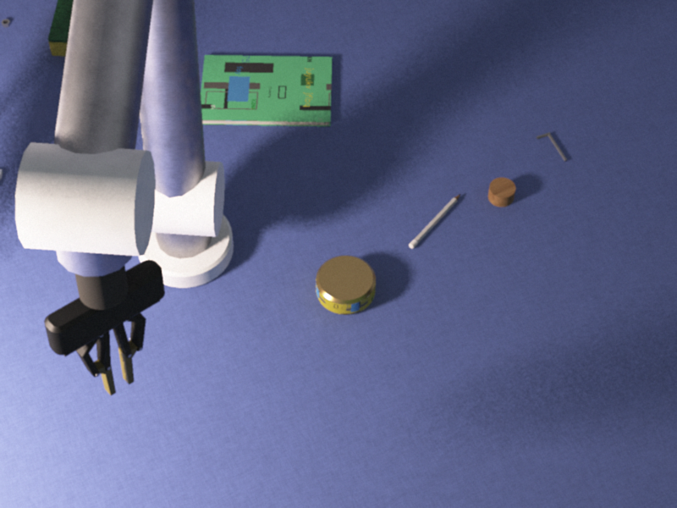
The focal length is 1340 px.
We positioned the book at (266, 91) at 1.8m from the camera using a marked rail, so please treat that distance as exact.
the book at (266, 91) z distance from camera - 1.8m
